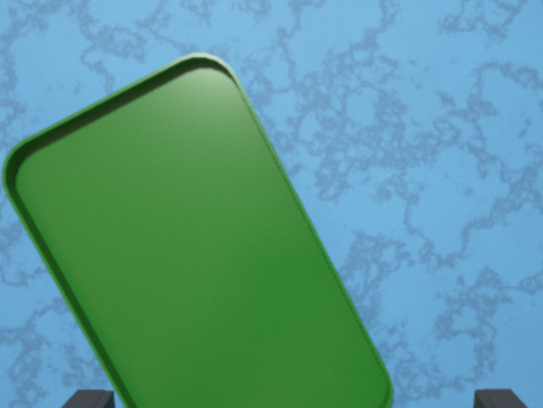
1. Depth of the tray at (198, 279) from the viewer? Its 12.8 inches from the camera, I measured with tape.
12.8 inches.
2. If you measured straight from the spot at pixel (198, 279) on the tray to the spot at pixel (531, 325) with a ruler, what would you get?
8.3 inches.
